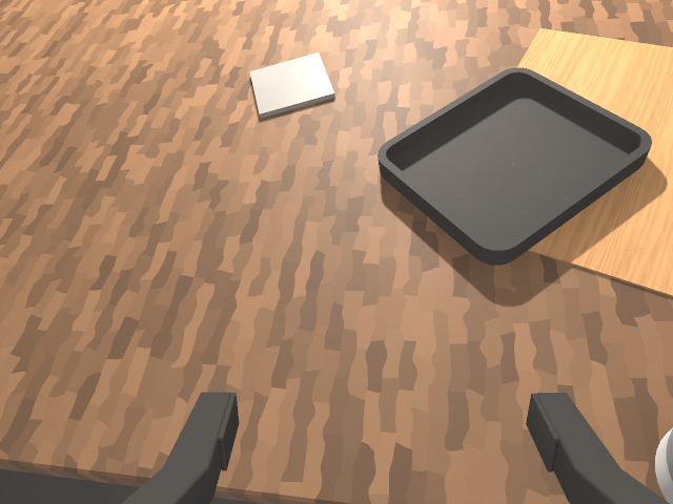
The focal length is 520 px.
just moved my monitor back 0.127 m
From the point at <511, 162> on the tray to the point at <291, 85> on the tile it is 0.24 m.
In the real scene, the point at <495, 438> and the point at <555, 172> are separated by 0.217 m, point to point.
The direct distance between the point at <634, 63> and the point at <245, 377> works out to 0.441 m.
